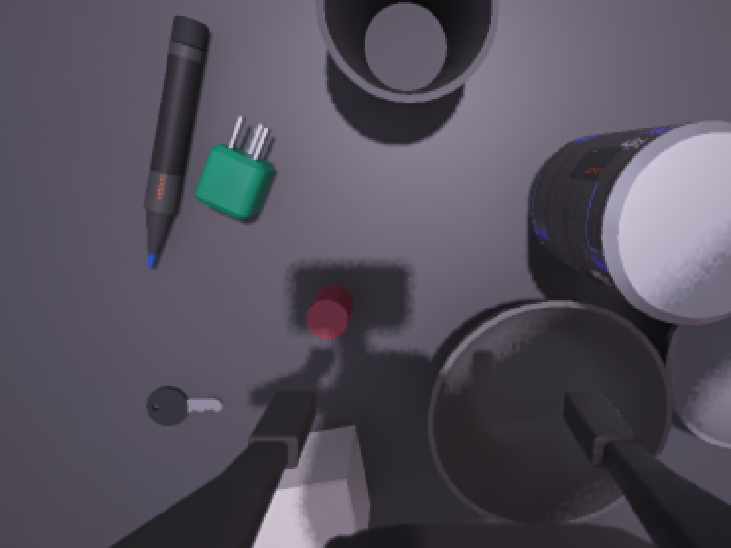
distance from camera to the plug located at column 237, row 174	251 mm.
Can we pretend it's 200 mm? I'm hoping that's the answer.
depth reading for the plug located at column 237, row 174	251 mm.
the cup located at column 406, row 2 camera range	250 mm.
